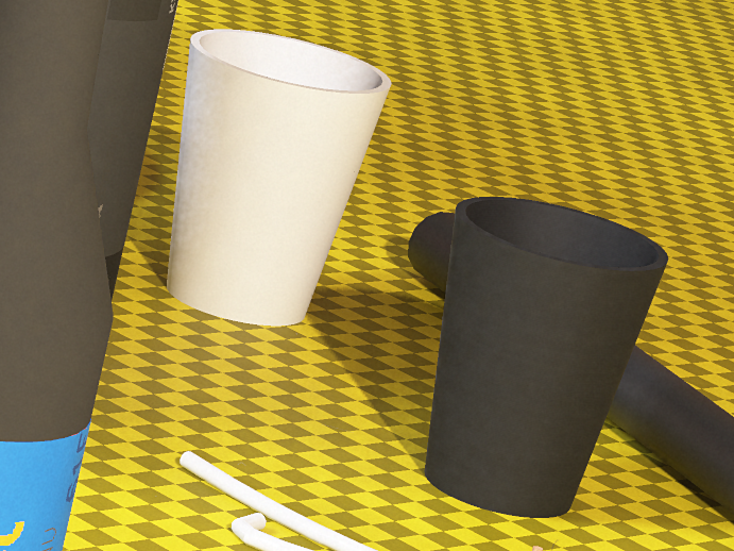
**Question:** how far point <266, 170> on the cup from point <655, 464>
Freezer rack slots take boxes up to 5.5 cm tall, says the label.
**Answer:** Approx. 15.9 cm.

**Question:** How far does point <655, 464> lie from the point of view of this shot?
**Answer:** Approx. 136.8 cm.

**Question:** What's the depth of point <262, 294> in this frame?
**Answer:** Approx. 141 cm.

